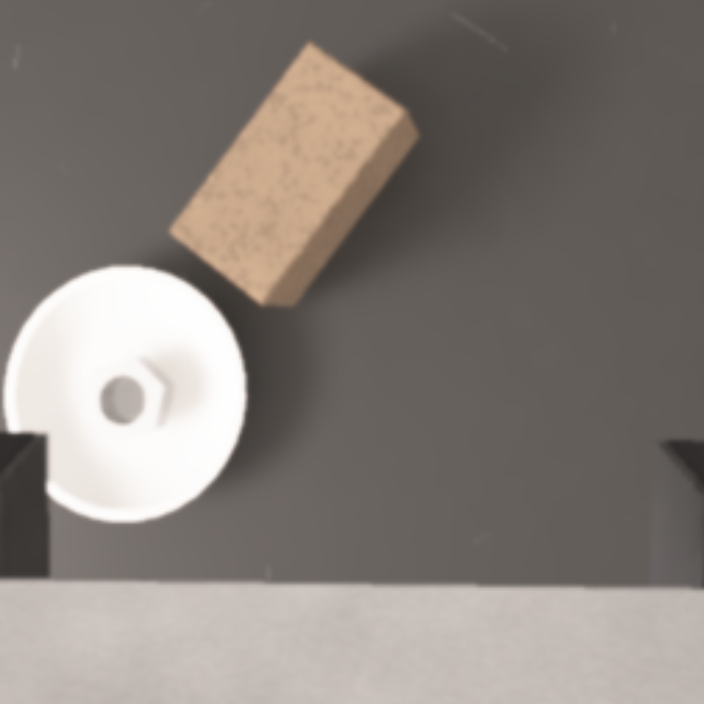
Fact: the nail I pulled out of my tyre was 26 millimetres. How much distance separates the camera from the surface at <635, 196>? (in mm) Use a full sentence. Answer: The distance from the camera to the surface at <635, 196> is 353 millimetres.
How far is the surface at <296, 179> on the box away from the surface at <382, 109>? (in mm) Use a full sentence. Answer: The 3D distance between the surface at <296, 179> on the box and the surface at <382, 109> comes to 34 millimetres.
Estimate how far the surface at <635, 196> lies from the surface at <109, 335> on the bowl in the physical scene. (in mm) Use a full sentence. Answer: Measured in 3D, the distance from the surface at <109, 335> on the bowl to the surface at <635, 196> is 187 millimetres.
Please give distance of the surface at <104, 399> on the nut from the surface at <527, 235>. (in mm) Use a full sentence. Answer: The straight-line distance between the surface at <104, 399> on the nut and the surface at <527, 235> is 154 millimetres.
